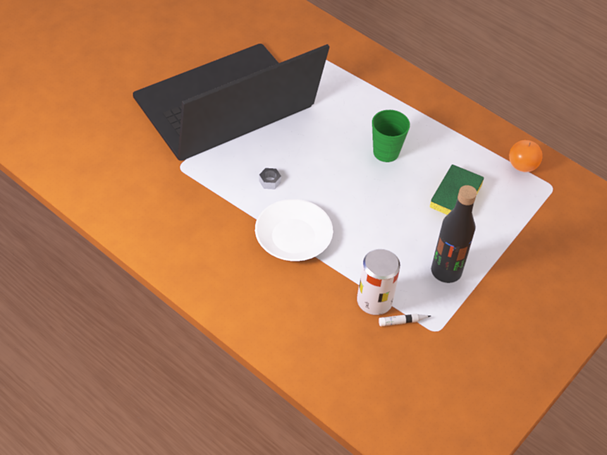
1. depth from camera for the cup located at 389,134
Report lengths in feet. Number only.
7
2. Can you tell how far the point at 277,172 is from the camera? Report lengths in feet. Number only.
7
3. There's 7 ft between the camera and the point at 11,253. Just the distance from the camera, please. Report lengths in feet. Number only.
7
